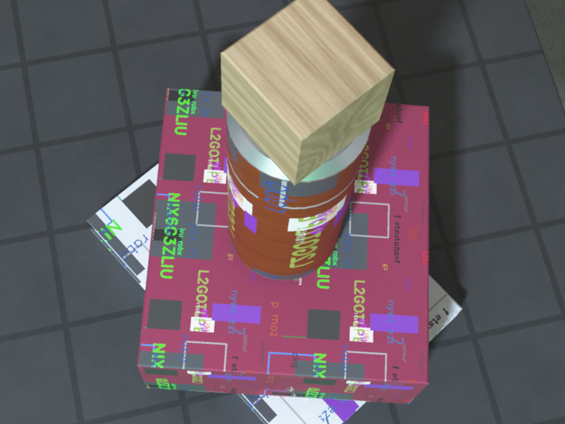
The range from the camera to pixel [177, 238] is 484 millimeters.
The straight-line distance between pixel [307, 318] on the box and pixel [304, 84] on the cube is 178 millimeters.
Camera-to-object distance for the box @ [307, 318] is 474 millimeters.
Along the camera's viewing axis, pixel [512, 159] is 589 millimeters out.
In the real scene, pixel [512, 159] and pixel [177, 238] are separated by 217 millimeters, point to point.
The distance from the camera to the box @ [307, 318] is 474 millimeters.
